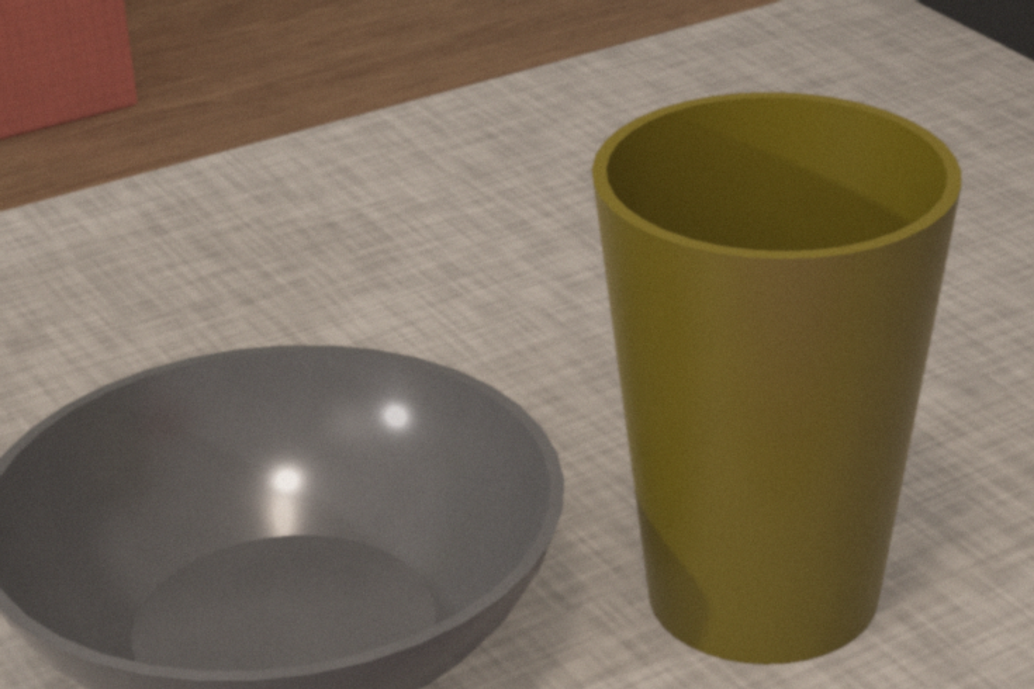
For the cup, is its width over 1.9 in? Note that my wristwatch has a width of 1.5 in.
Yes
